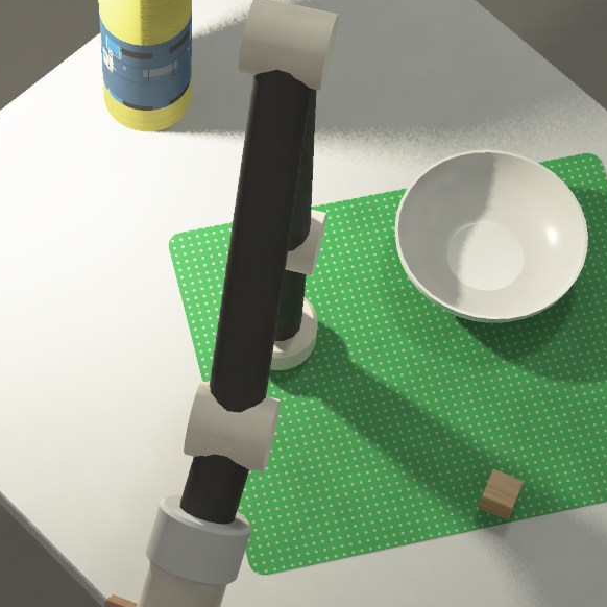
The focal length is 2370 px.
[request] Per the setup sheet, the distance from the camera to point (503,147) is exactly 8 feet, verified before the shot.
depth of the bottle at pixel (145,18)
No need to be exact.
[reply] 7 feet
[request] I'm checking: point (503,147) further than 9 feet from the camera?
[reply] no
